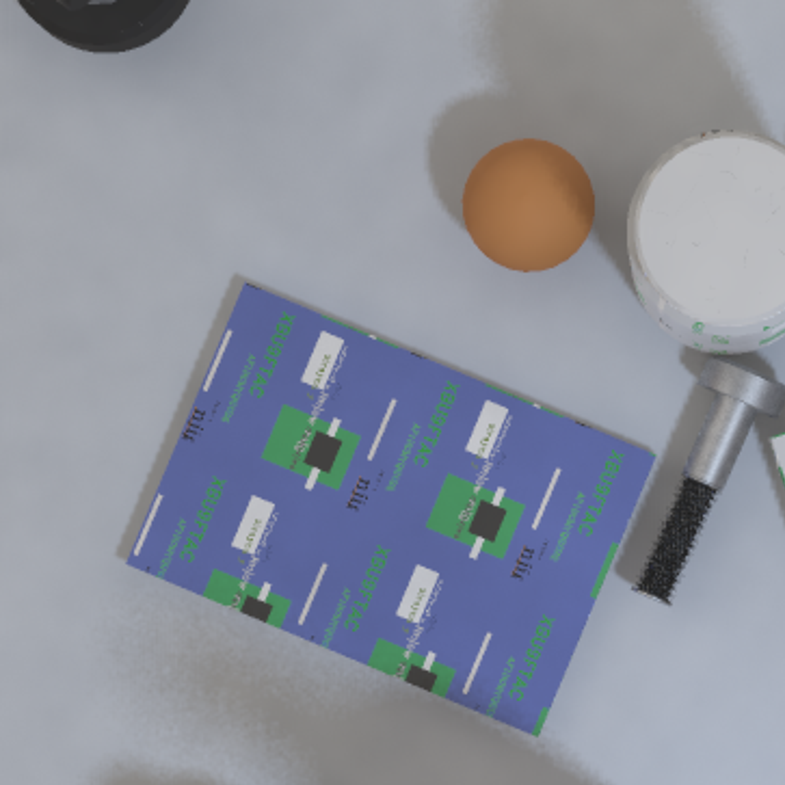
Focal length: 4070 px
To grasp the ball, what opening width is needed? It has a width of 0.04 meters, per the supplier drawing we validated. 0.04 meters.
